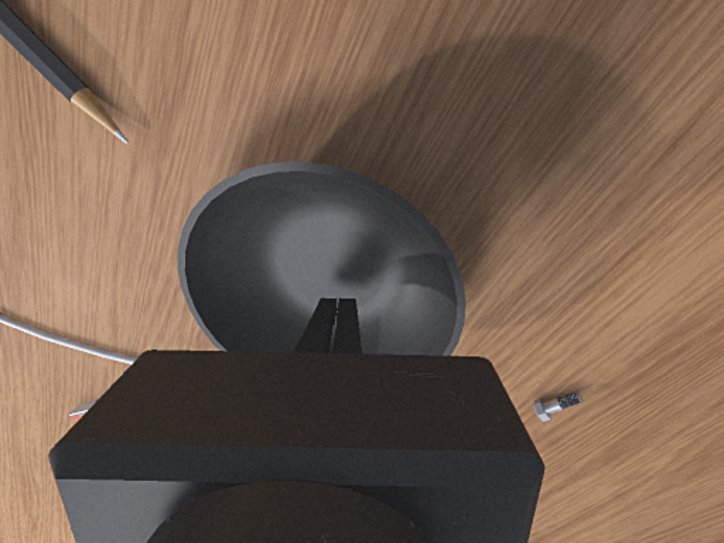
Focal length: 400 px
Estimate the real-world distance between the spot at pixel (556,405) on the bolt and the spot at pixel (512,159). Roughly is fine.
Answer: 12 cm.
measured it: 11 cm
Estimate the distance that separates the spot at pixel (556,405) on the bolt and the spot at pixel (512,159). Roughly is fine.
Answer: 11 cm.
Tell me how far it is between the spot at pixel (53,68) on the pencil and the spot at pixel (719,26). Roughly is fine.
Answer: 19 cm.
